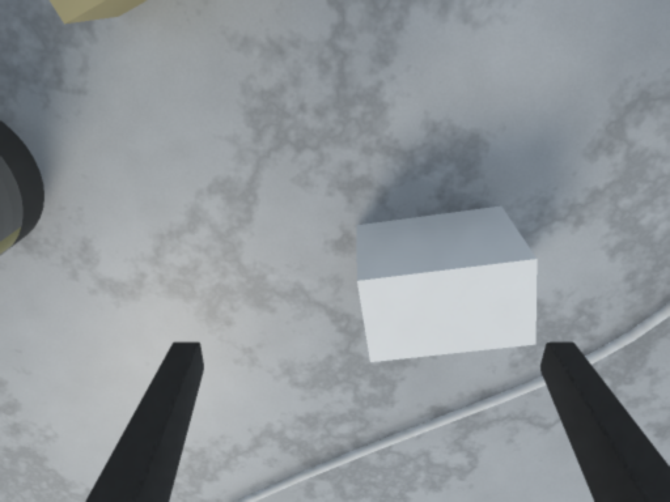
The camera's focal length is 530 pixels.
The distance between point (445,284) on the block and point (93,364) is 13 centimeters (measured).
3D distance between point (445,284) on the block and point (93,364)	13 centimeters
